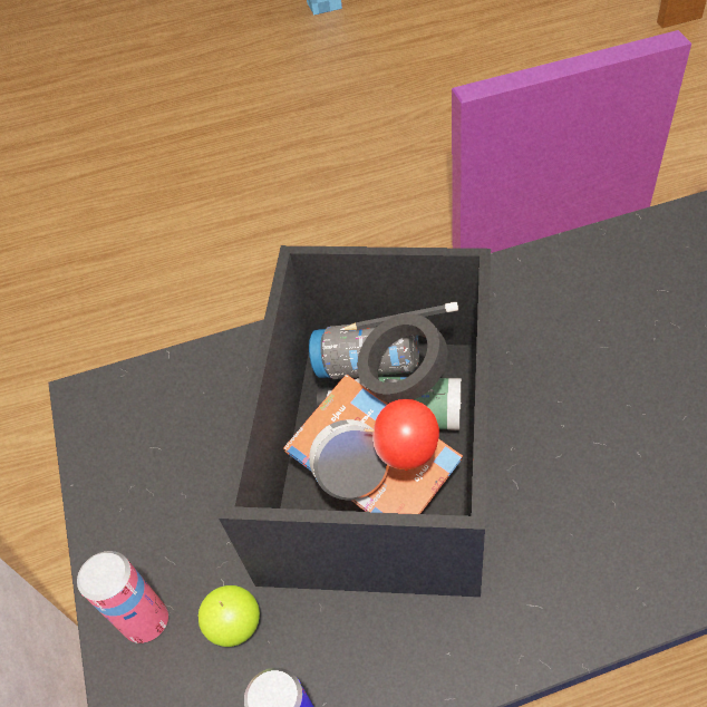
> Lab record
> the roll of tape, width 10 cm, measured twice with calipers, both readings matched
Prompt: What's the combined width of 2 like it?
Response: 20 cm

